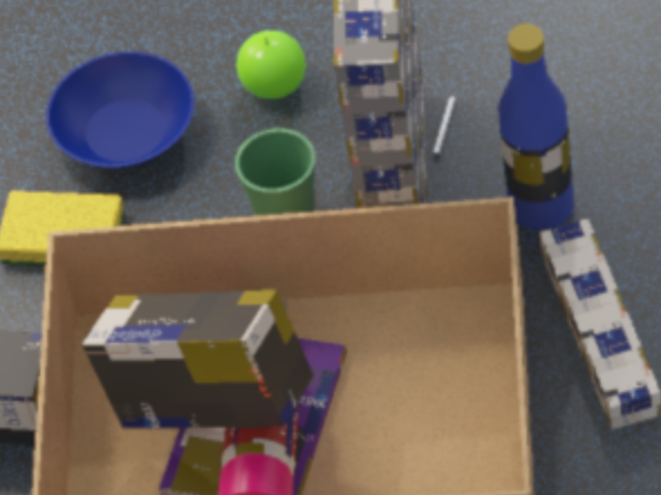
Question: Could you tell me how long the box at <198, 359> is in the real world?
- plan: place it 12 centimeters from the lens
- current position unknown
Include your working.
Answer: Depth ~ 261.7 cm
Endpoints: (90, 362), (306, 358)
Span in pixels = sqrt((306 - 90)**2 + (362 - 358)**2) = 216 px
Focal length ~ 3160 px
Real span = depth * span in pixels / focal length = 261.7 * 216 / 3160 = 17.9 cm
